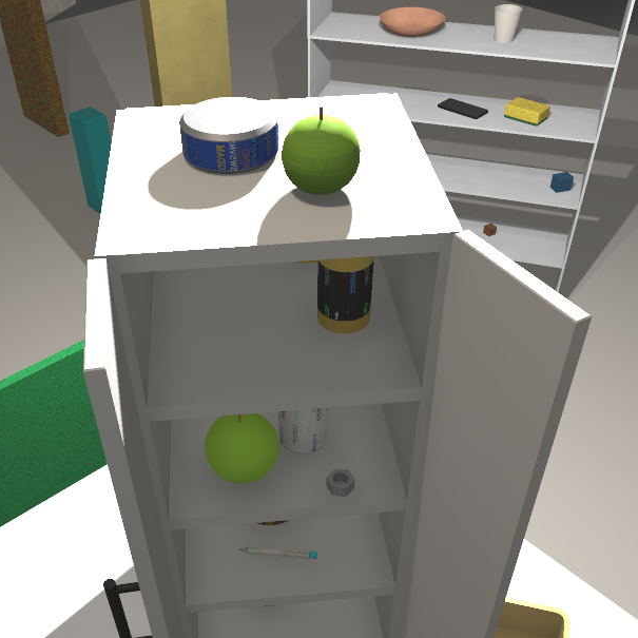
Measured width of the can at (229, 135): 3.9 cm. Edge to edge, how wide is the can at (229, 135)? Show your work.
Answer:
Physical size = 3.9 cm (from the question)
Answer: 3.9 cm
